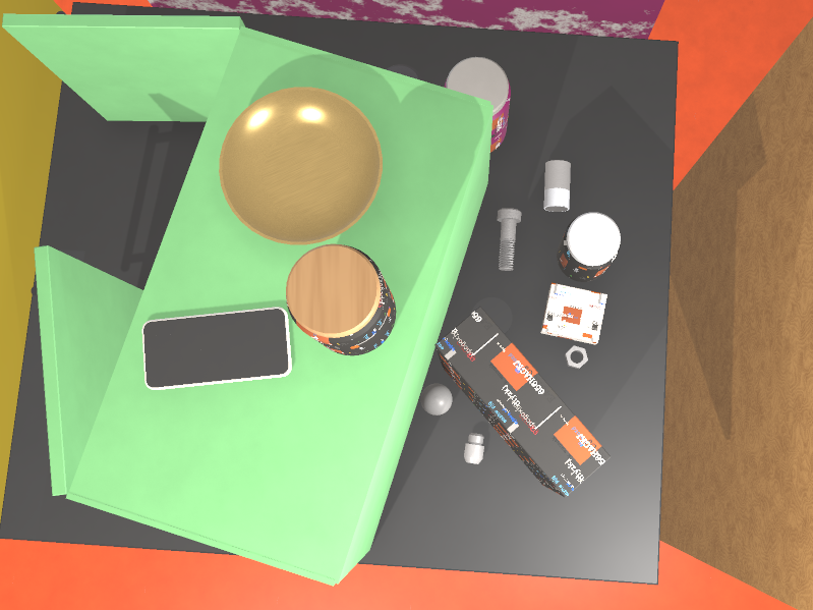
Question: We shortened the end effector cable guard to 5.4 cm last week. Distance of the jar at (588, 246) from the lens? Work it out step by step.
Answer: True size ≈ 6.5 cm
Edge pixels: (563, 234), (612, 259)
Apparent size = √((612 - 563)² + (259 - 234)²) = 55 px
Focal length ≈ 950 px
Distance = focal length × true size / apparent size = 950 × 6.5 / 55 = 112.3 cm
